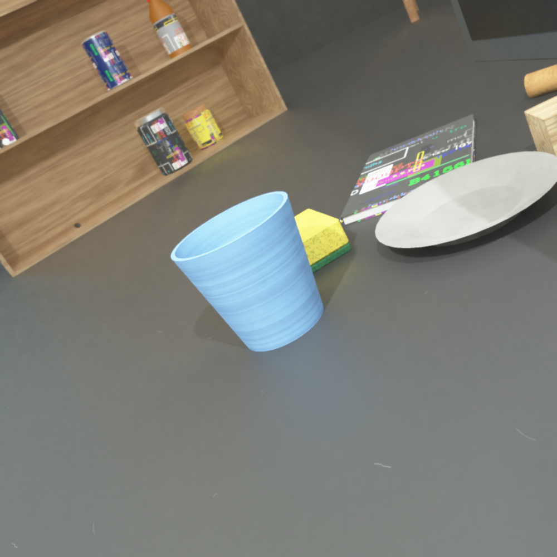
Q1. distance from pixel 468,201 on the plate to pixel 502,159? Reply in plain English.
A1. Around 4.8 cm.

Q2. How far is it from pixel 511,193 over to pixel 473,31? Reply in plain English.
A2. Roughly 18.1 cm in a straight line.

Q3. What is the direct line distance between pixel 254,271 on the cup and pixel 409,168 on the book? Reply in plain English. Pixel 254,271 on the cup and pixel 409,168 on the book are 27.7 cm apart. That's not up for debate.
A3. That's given as 27.7 cm.

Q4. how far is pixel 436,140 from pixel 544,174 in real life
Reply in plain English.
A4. It comes to 22.4 cm.

